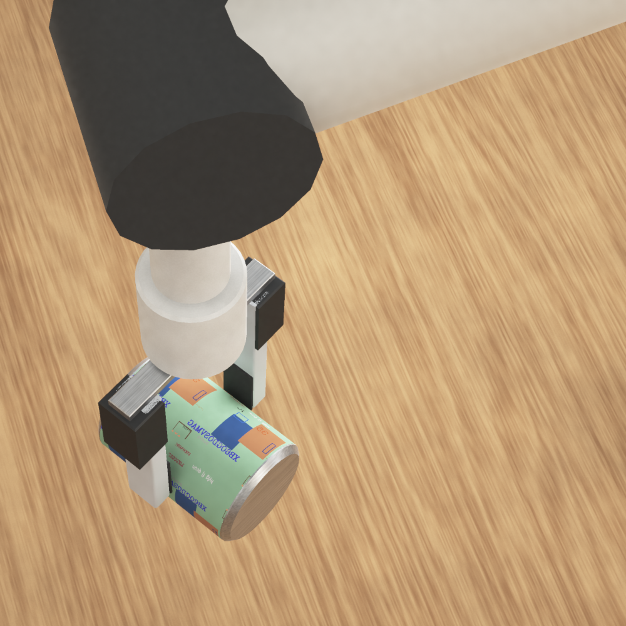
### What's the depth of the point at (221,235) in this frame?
27.9 inches

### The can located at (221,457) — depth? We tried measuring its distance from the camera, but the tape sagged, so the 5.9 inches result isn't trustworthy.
37.5 inches

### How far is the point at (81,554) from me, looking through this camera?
49.8 inches

